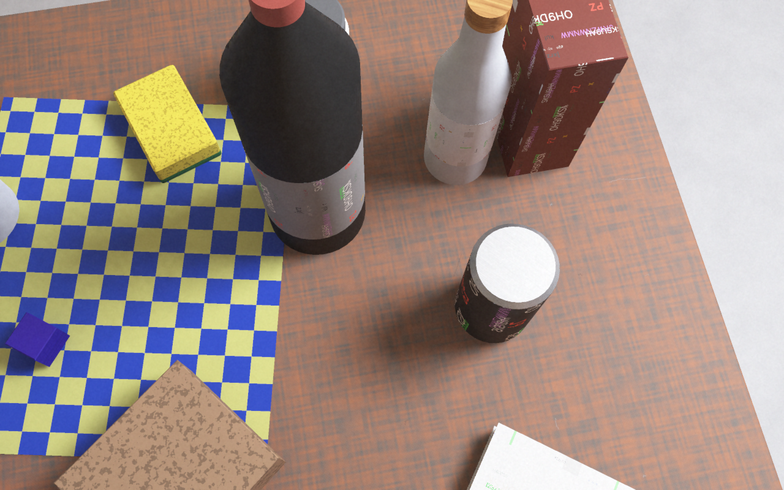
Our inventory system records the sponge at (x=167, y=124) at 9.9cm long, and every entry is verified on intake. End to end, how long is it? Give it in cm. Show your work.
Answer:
Actual size = 9.9 cm, as given
So the length is 9.9 cm.
